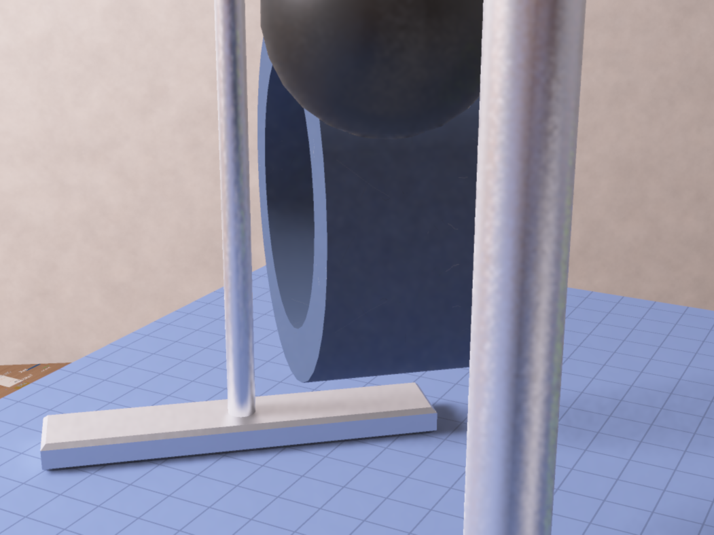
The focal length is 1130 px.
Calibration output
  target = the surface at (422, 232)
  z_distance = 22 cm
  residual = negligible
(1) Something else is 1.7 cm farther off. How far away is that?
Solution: Going by the figure you gave, it's 23.7 cm.
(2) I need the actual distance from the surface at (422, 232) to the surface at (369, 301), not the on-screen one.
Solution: 1.8 cm
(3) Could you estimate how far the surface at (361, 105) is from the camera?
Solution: The depth is 14.9 cm.
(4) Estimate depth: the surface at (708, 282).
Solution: 227.2 cm.
